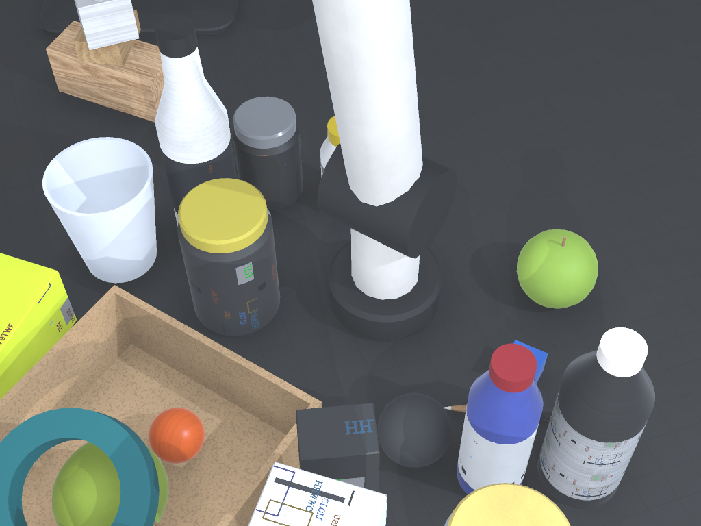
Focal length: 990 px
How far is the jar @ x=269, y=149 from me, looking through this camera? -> 88cm
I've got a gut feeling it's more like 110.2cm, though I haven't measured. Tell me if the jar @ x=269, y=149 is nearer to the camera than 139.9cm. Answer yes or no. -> Yes
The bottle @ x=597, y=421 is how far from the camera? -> 65.8cm
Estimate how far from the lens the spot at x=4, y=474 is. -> 66.5cm
